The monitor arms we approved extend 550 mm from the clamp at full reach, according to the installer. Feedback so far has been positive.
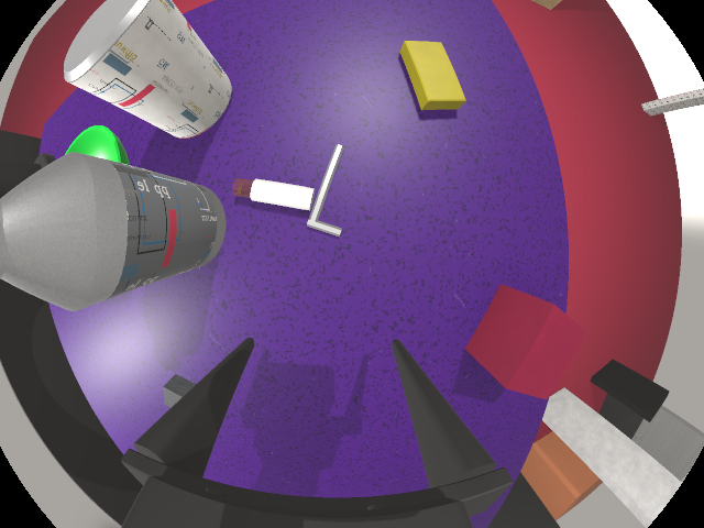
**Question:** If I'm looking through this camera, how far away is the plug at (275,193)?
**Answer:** 151 mm

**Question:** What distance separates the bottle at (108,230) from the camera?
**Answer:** 56 mm

